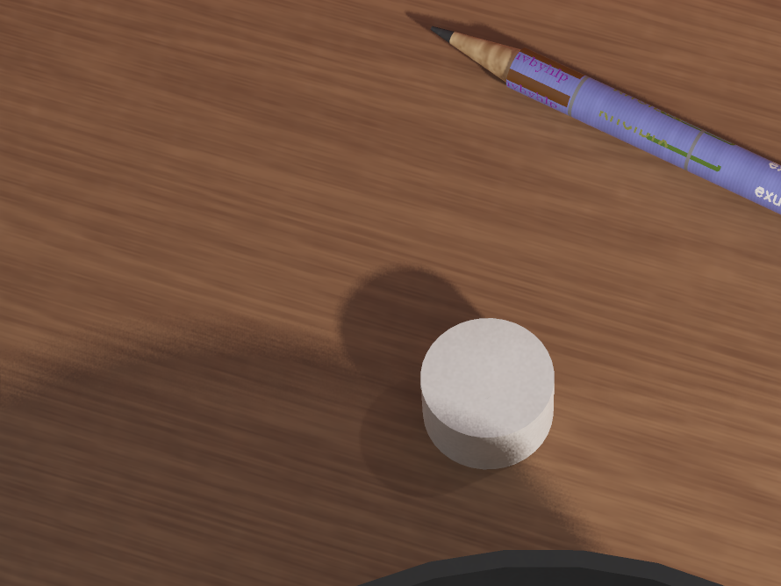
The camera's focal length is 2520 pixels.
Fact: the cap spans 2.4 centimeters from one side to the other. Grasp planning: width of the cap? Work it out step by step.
Actual size = 2.4 cm (given)
There's nothing to calculate: the width is 2.4 cm.
